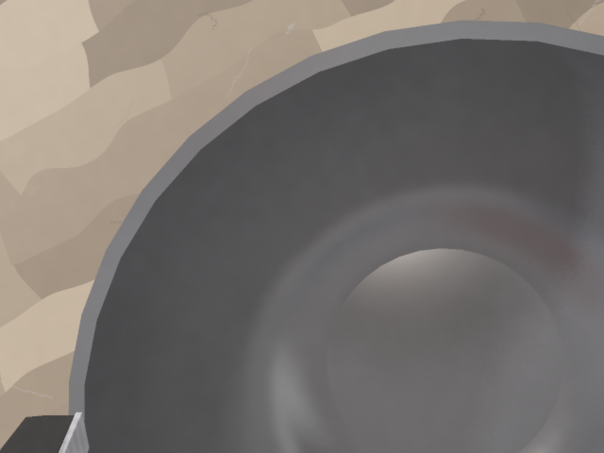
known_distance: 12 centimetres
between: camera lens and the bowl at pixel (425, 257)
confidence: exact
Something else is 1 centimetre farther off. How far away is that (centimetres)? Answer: 13
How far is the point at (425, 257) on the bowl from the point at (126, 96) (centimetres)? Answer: 6.6
